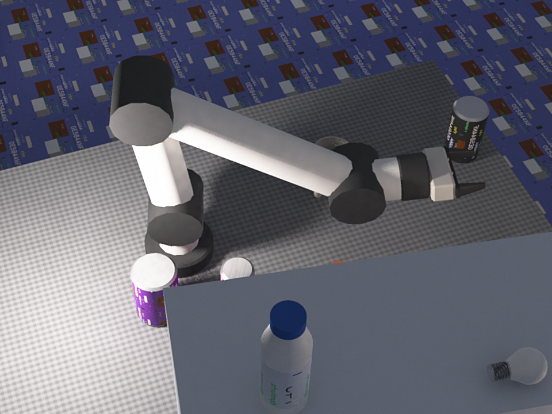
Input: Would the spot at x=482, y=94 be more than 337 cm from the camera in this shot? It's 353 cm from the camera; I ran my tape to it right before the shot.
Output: yep
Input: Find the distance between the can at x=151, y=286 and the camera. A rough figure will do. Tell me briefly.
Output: The camera is separated from the can at x=151, y=286 by 175 cm.
